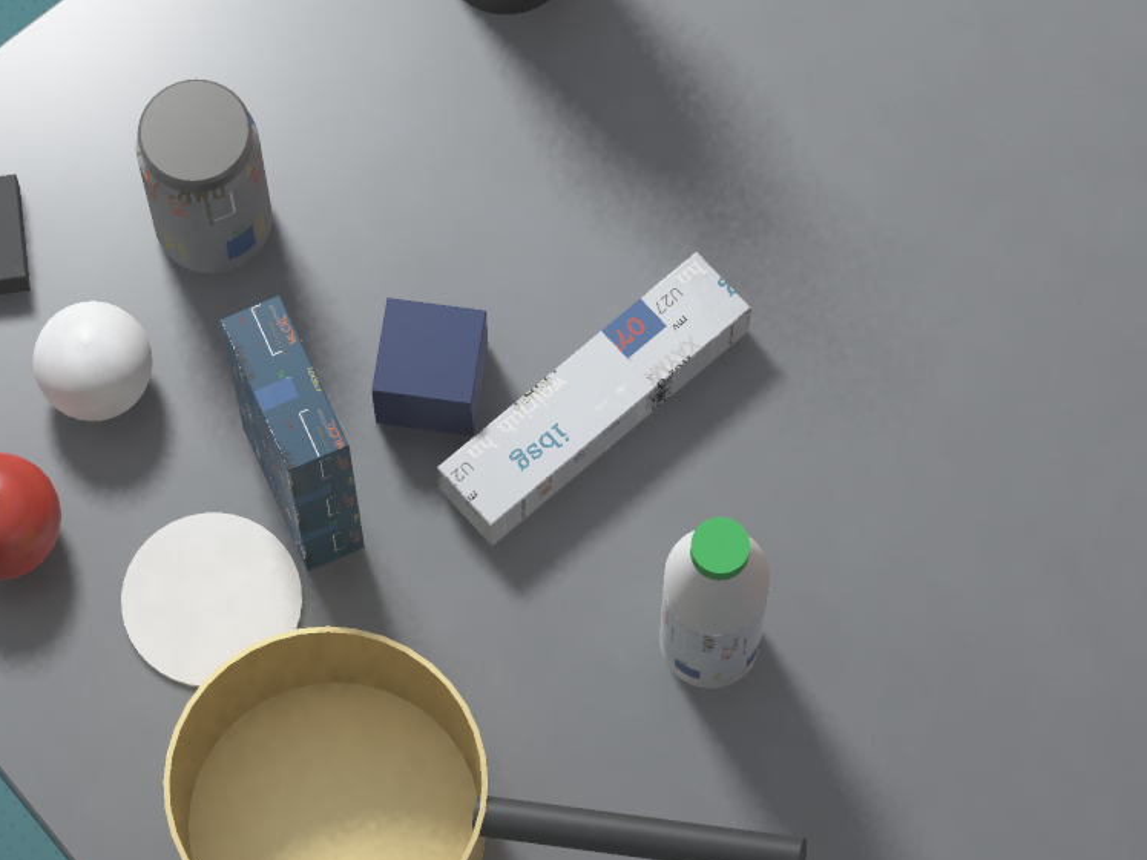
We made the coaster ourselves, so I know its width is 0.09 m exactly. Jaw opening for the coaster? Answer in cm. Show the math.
True size = 9.0 cm (your figure)
No estimate is needed, so the answer is 9.0 cm.
